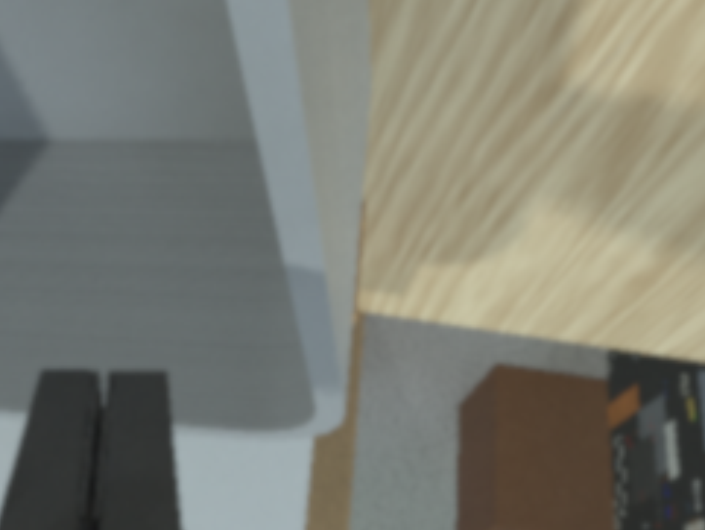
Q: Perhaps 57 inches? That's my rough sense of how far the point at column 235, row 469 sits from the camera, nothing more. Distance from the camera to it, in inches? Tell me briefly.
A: 57.7 inches.
